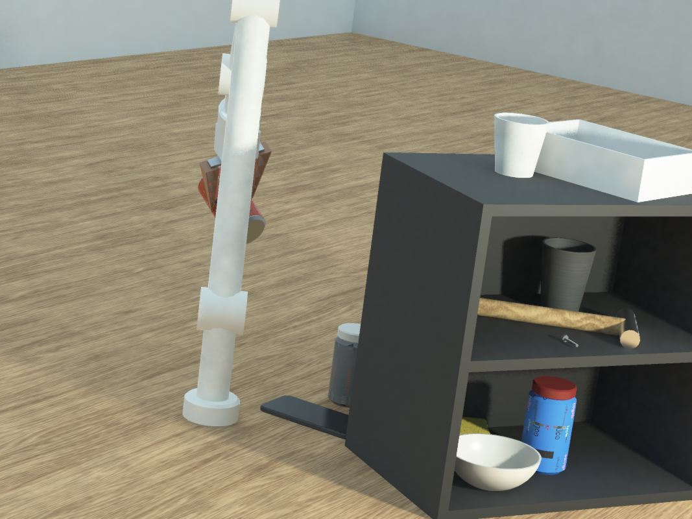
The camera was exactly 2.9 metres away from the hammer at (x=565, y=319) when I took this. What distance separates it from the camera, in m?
2.9 metres
